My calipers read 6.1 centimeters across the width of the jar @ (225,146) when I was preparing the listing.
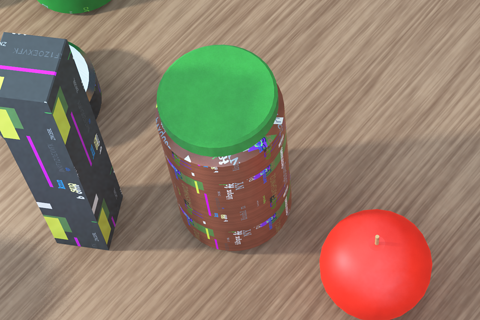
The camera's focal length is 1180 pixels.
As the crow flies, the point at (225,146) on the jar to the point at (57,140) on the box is 7.7 centimeters.
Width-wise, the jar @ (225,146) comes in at 6.1 centimeters.
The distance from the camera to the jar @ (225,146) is 53.9 centimeters.
